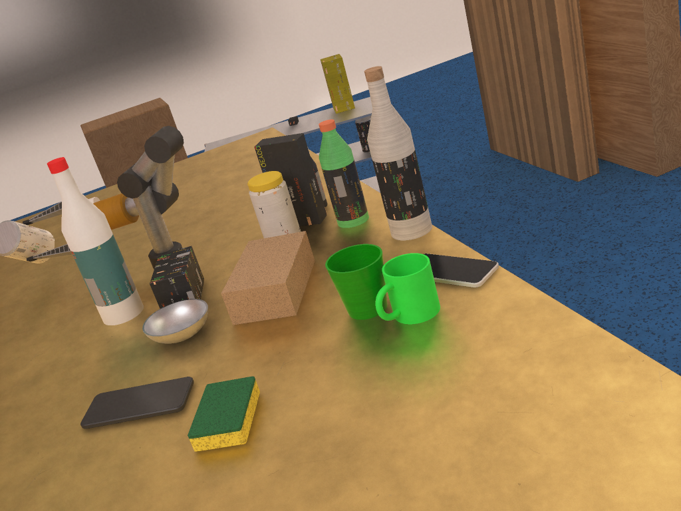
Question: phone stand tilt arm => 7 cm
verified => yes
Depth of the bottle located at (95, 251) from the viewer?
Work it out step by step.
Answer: Real size ≈ 30.6 cm
Endpoints: (54, 159), (127, 321)
Size in the image = √((127 - 54)² + (321 - 159)²) = 178 px
Focal length ≈ 770 px
Depth = focal length × real size / size in the image = 770 × 30.6 / 178 = 132.4 cm
